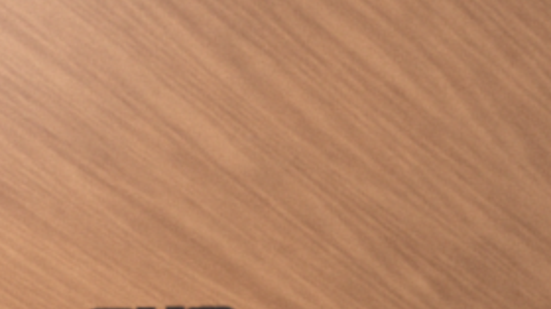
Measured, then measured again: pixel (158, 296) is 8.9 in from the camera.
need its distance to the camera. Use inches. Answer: 8.9 in
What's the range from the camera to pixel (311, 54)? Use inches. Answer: 7.9 in
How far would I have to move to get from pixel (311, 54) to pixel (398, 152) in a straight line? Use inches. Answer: 1.5 in
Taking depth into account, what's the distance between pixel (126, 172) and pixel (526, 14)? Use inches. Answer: 4.4 in
